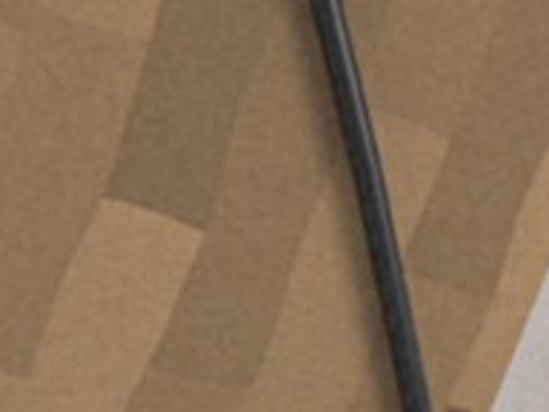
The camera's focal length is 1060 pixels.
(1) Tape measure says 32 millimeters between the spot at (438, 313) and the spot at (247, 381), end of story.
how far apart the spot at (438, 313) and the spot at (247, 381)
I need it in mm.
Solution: 32 millimeters
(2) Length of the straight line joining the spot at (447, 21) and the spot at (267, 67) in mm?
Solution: 28 millimeters
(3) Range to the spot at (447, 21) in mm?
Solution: 157 millimeters
